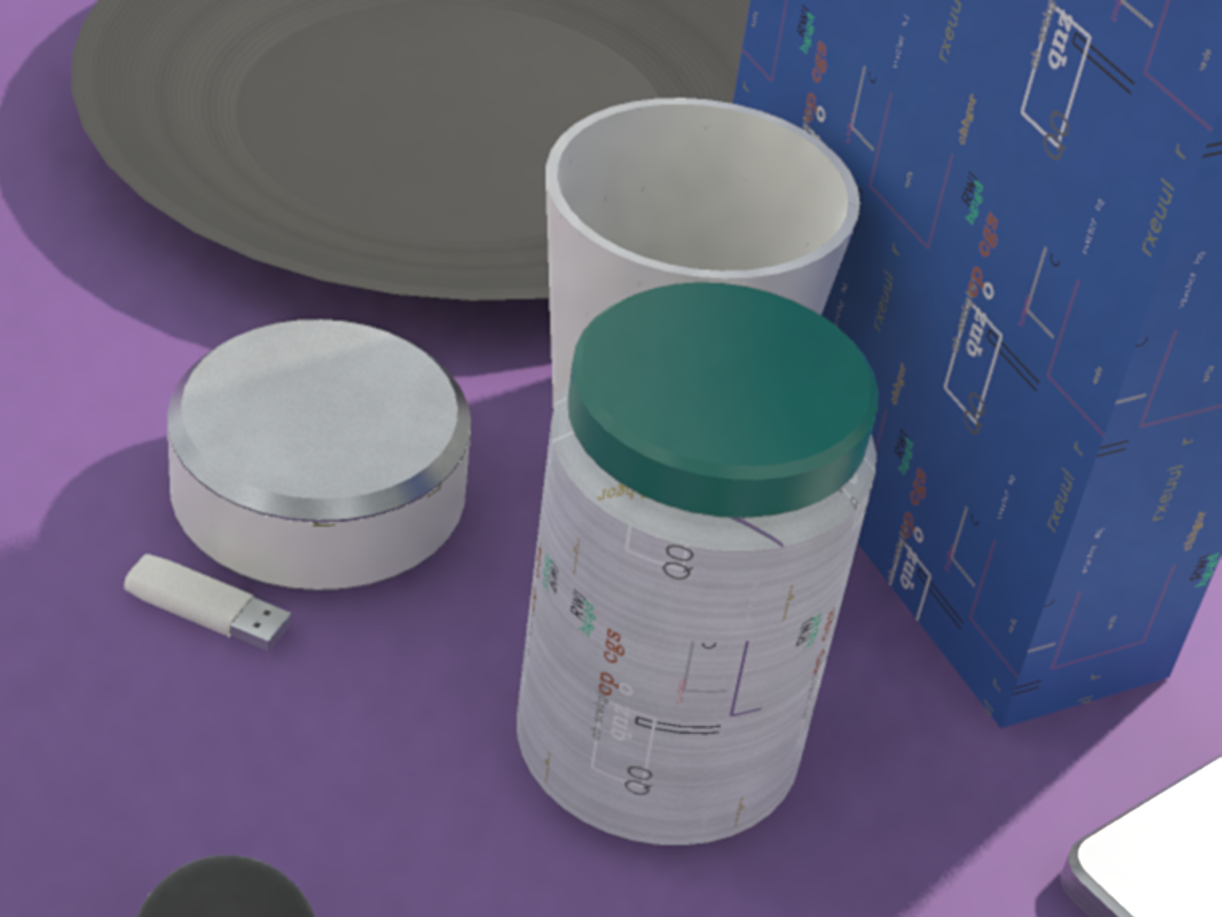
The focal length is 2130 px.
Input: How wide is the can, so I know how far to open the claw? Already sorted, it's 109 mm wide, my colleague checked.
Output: 109 mm
